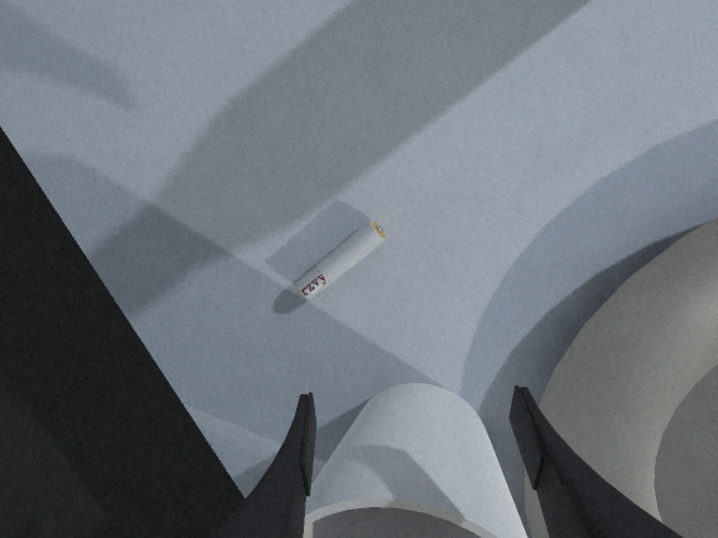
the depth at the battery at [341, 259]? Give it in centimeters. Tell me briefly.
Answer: The battery at [341, 259] has a depth from the camera of 19.9 centimeters.
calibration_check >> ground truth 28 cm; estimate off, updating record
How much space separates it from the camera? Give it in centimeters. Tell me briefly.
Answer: The camera sees the battery at [341, 259] at a depth of 28 centimeters.
